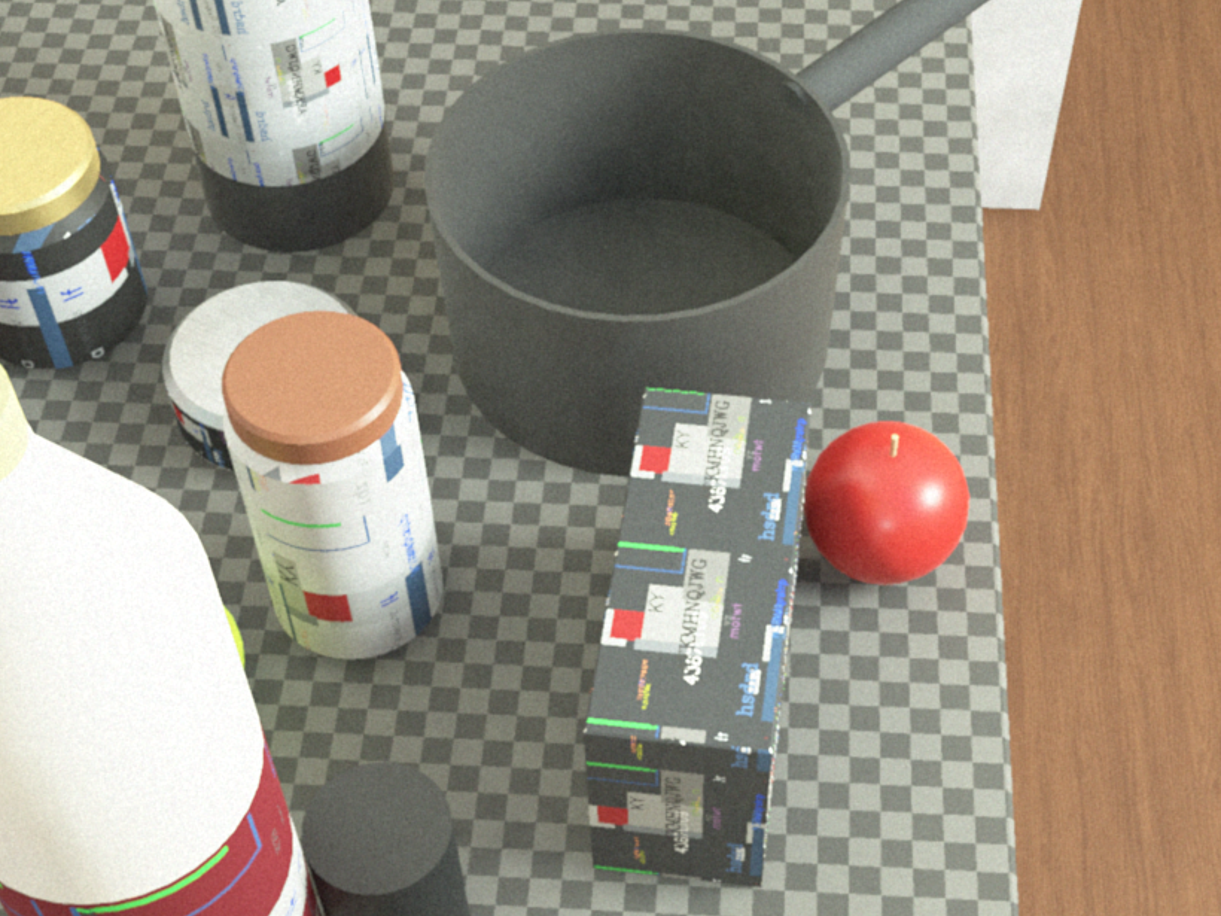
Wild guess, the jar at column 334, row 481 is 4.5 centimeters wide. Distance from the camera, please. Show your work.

True span ≈ 6.4 cm
Edge pixels: (247, 509), (422, 459)
Apparent span = √((422 - 247)² + (509 - 459)²) = 182 px
Focal length ≈ 1980 px
Depth = focal length · true span / apparent span = 1980 · 6.4 / 182 = 69.6 cm
